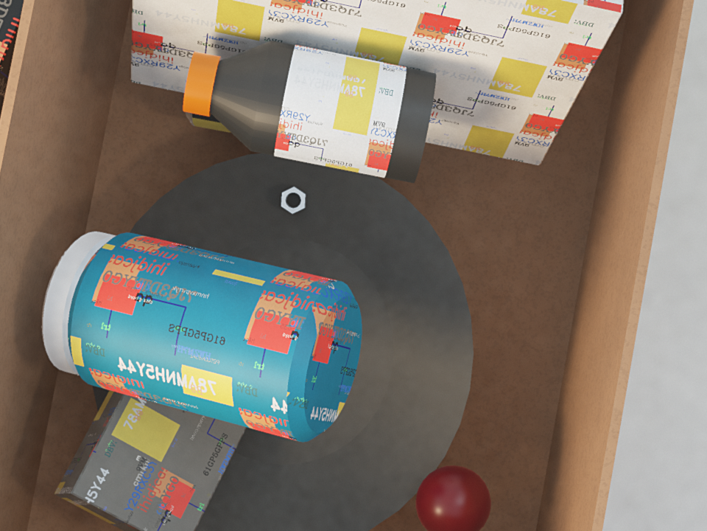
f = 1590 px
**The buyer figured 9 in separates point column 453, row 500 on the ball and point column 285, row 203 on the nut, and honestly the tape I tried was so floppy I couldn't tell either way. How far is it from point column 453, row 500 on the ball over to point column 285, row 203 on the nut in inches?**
7.4 in

